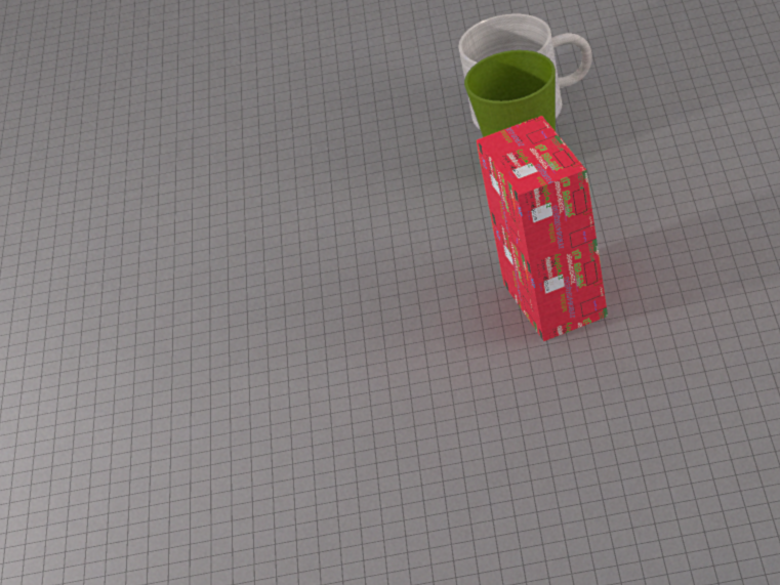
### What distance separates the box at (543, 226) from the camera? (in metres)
1.56

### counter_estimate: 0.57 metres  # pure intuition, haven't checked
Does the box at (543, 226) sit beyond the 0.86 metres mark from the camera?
Yep

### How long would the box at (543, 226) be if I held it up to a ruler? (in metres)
0.18

